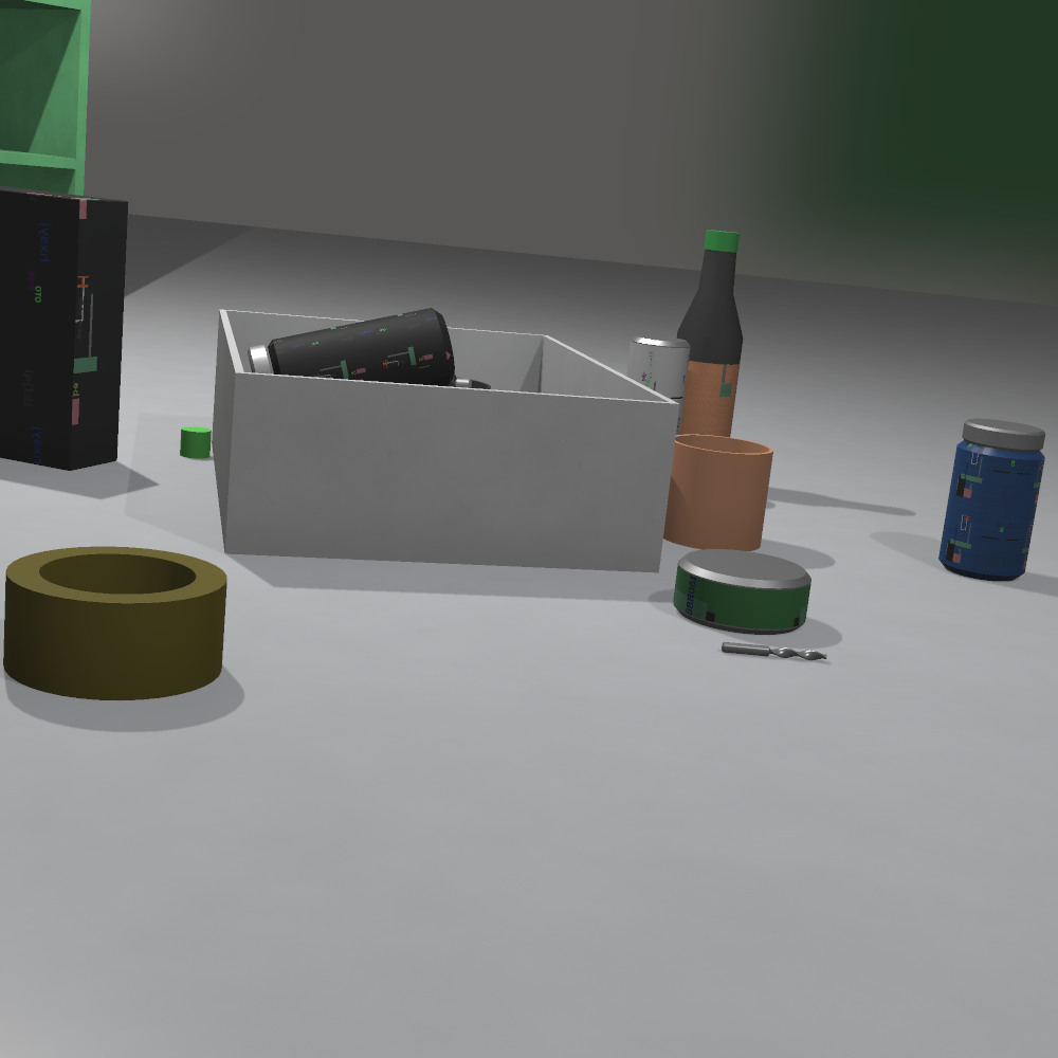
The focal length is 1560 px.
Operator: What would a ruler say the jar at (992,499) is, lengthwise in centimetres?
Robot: roughly 11.9 cm
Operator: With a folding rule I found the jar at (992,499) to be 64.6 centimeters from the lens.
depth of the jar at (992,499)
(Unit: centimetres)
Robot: 64.6 cm
